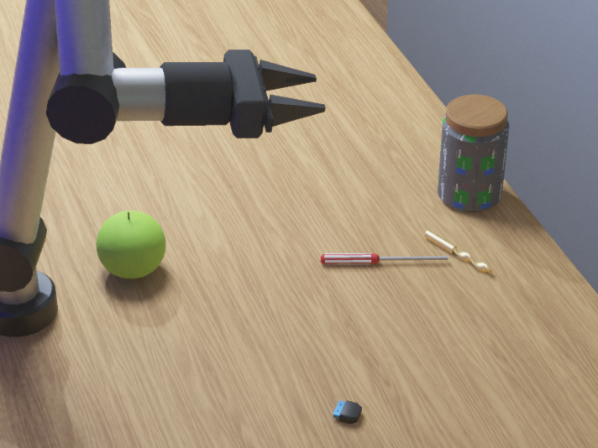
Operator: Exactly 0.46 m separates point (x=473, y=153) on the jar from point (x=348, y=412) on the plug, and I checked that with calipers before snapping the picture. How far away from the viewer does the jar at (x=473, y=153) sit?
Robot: 2.12 m.
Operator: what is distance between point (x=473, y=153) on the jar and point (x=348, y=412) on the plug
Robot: 0.46 m.
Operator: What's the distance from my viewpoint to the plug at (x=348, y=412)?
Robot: 1.85 m.
